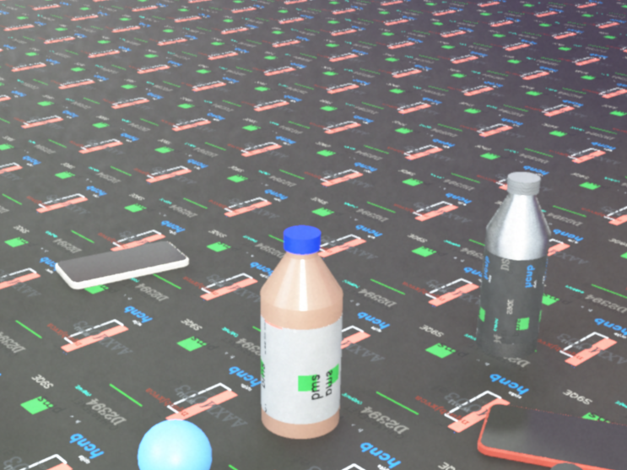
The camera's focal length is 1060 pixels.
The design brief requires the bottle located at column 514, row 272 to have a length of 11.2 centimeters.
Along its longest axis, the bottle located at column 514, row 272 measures 18.2 centimeters.
